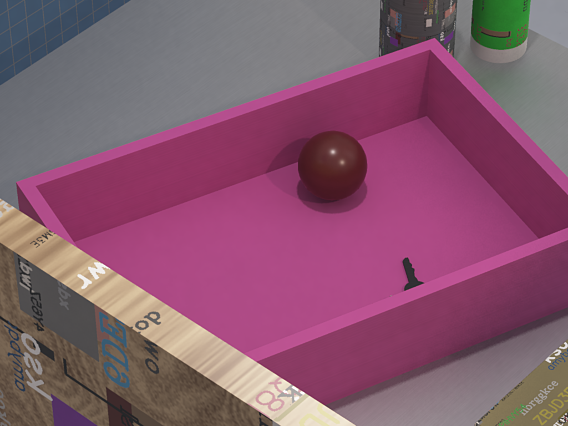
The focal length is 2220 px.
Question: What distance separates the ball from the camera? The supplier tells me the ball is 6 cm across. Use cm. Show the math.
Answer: True size ~ 6.0 cm, as given
Edges: (298, 165), (367, 165)
Apparent size = 367 - 298 = 69 px
Distance from the camera = focal length * true size / apparent size = 2220 * 6.0 / 69 = 193.0 cm
